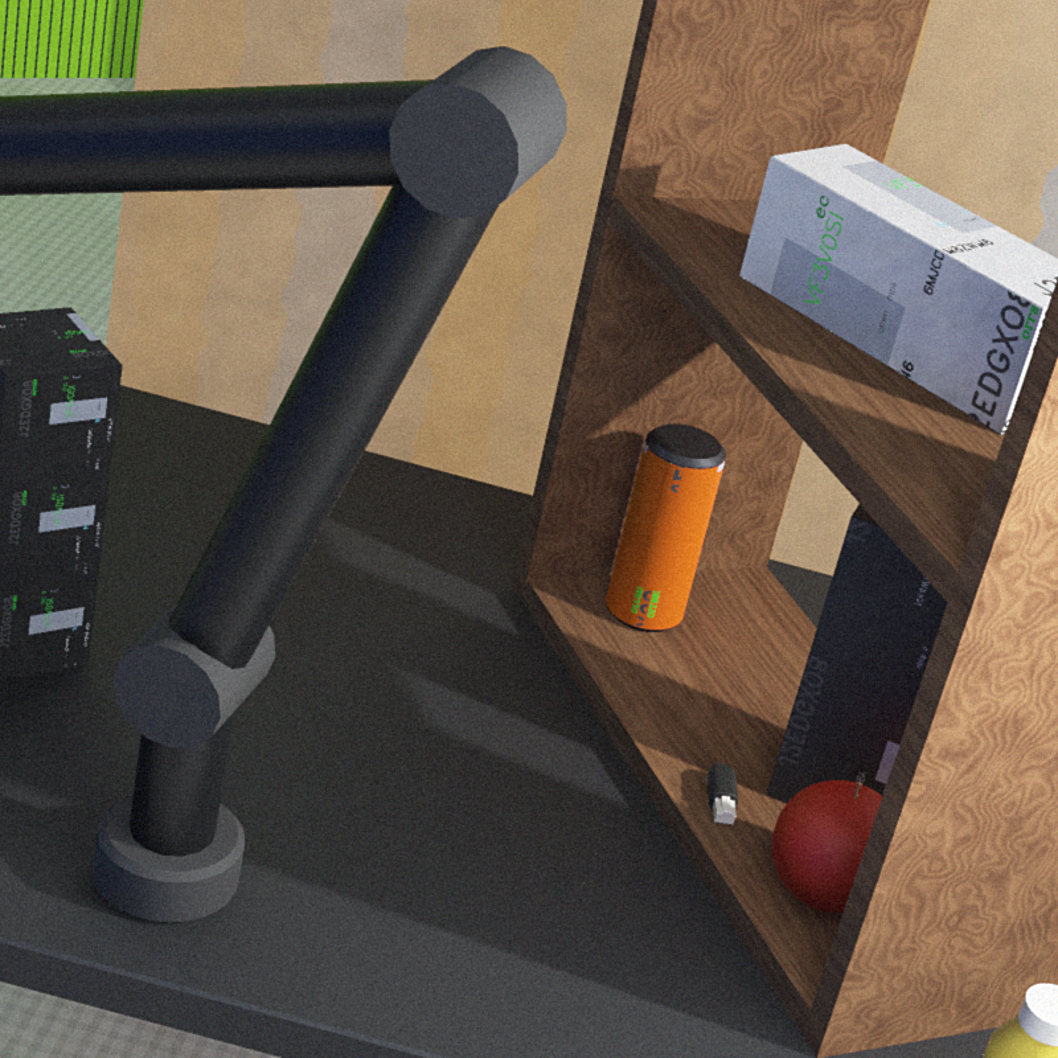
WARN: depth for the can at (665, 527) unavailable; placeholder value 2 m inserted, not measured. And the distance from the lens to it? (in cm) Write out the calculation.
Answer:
Physical size: about 5.2 cm
Opposite edges: (626, 518), (704, 538)
Apparent size = sqrt((704 - 626)^2 + (538 - 518)^2) = 81 px
Focal length: about 2260 px
Depth = focal length * physical size / apparent size = 2260 * 5.2 / 81 = 145.1 cm
